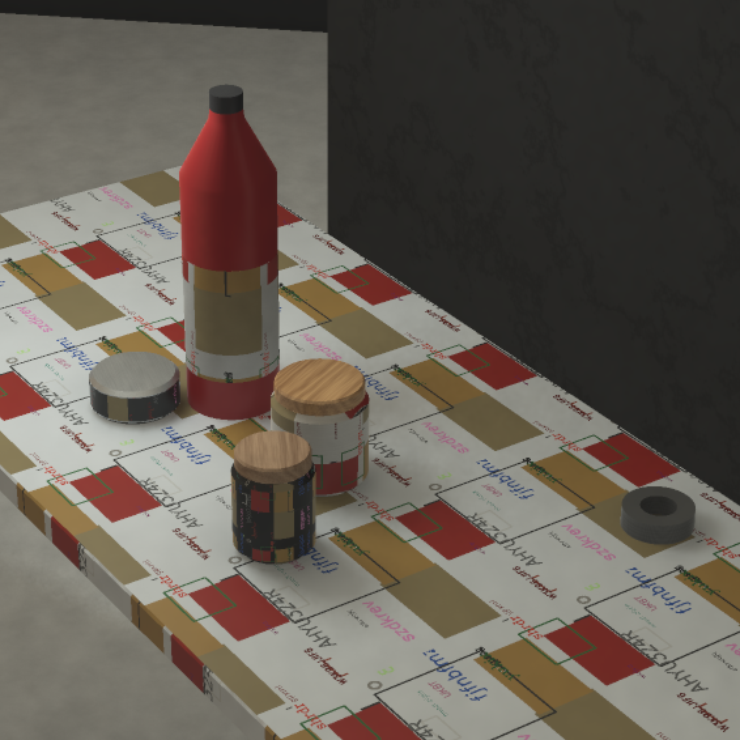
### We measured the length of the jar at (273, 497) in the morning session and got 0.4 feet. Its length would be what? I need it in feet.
0.4 feet

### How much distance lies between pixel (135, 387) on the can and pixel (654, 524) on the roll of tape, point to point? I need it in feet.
1.8 feet

